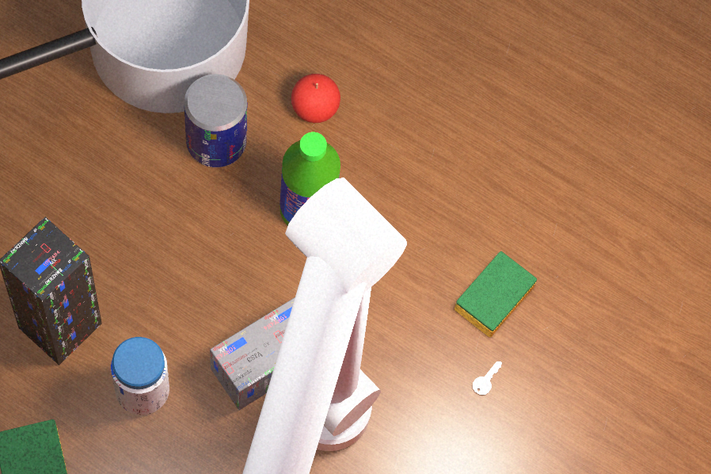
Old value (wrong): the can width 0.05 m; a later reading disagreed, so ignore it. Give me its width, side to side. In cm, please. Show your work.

Depth ≈ 224.4 cm
Endpoints: (185, 120), (246, 120)
Apparent span = 246 - 185 = 61 px
Focal length ≈ 1920 px
Actual span = depth · apparent span / focal length = 224.4 · 61 / 1920 = 7.1 cm
